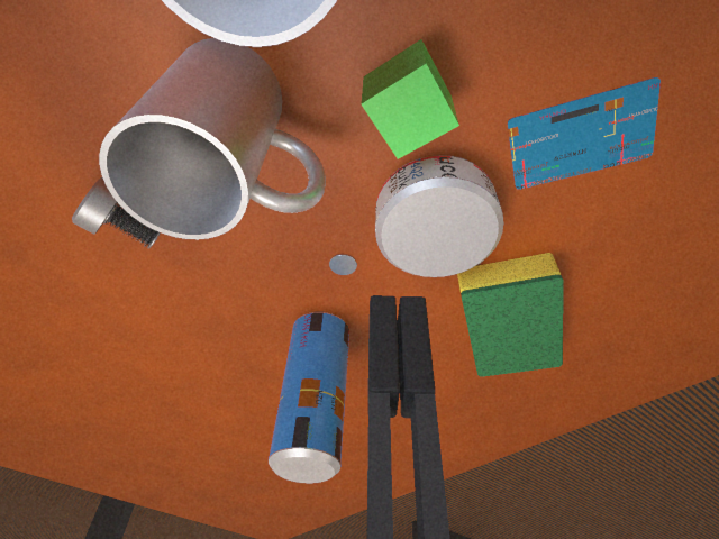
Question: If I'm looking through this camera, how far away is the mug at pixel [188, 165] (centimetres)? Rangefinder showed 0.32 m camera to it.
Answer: 32 cm

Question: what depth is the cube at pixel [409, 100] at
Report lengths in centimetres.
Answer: 28.8 cm

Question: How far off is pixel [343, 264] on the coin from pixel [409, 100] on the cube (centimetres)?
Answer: 19.4 cm

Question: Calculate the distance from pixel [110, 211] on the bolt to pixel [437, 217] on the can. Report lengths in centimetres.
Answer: 26.7 cm

